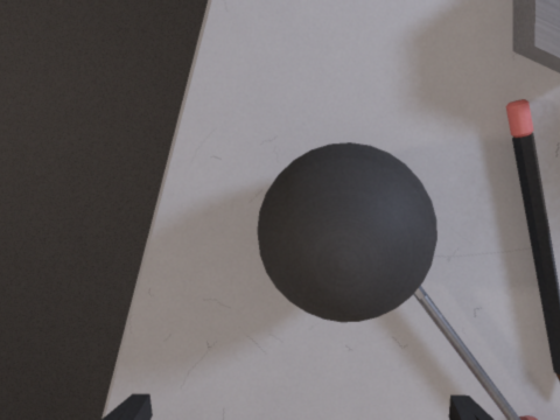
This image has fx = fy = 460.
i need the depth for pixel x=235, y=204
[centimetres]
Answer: 18.2 cm.
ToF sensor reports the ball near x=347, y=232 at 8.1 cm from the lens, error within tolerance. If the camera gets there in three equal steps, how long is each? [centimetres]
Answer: 2.7 cm.
